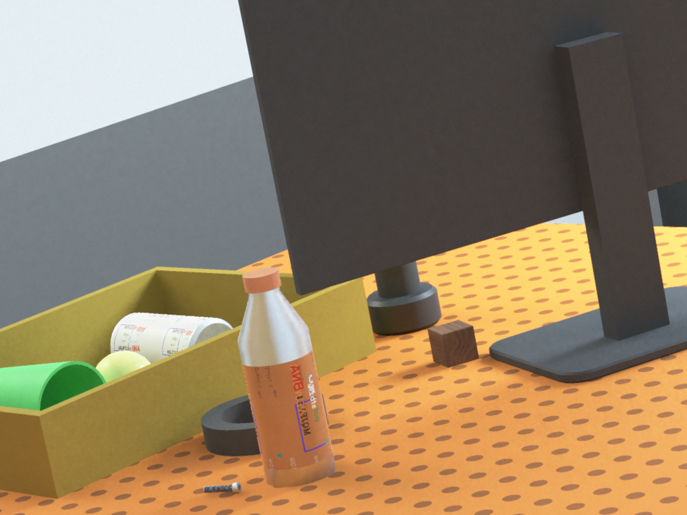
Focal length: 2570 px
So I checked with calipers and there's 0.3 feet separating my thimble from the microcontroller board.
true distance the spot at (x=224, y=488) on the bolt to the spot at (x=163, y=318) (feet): 1.2
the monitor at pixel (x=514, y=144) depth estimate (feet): 7.4
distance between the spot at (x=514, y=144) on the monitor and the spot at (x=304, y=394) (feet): 1.1
